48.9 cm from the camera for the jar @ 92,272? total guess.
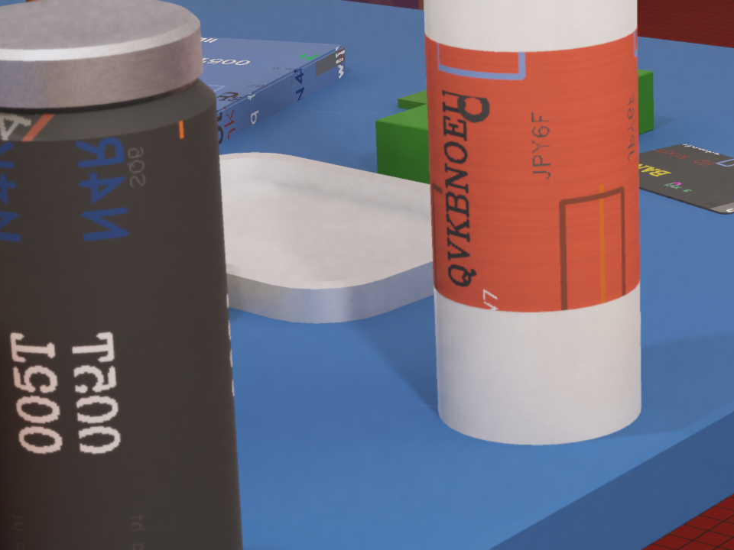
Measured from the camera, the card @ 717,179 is 101.7 cm away.
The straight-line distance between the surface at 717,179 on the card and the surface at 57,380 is 45.1 cm.
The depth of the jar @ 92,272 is 61.2 cm.
